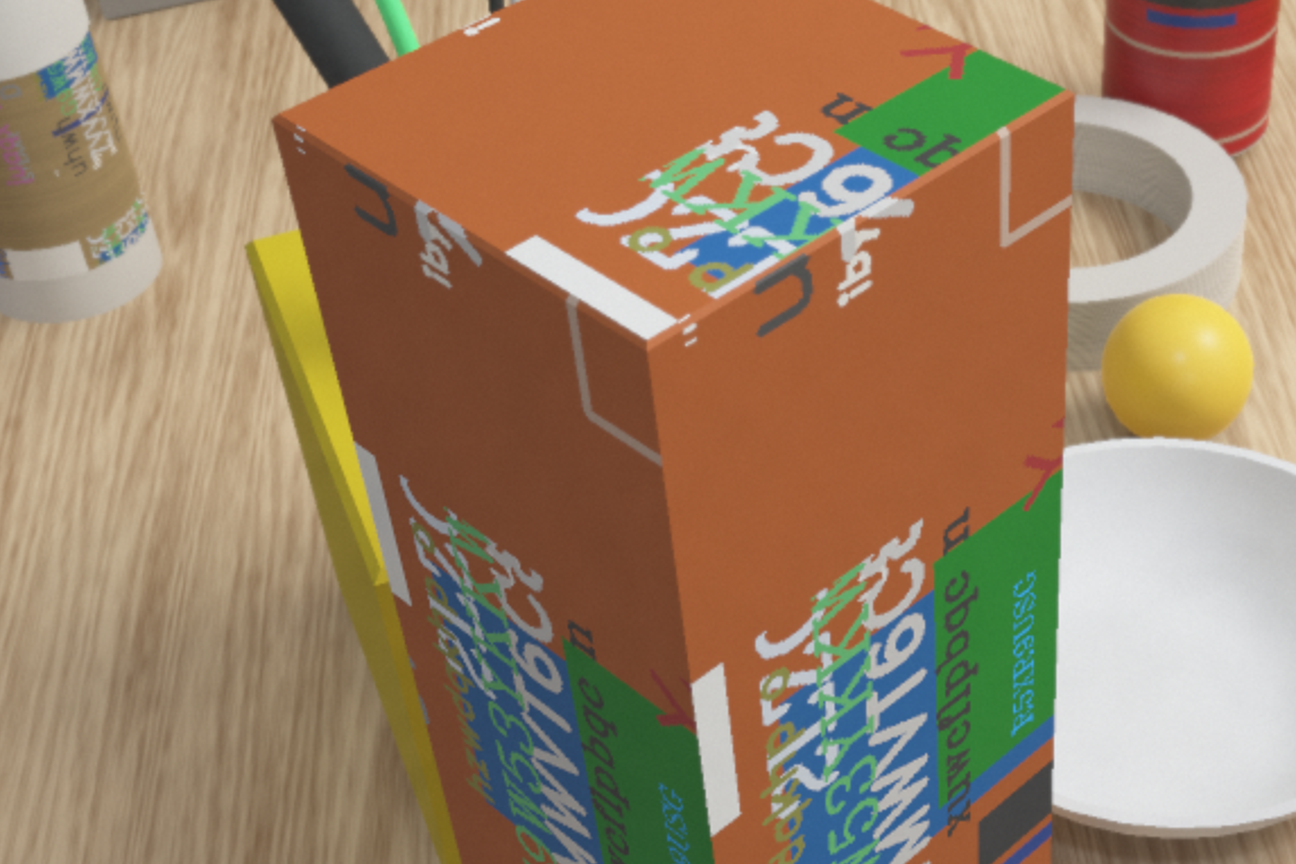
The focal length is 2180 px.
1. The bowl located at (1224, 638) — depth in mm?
521 millimetres
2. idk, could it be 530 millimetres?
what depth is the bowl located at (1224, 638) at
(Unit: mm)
521 millimetres
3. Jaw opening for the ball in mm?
38 millimetres
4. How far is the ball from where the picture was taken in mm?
552 millimetres
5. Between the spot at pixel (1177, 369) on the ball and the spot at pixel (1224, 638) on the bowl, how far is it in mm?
74 millimetres
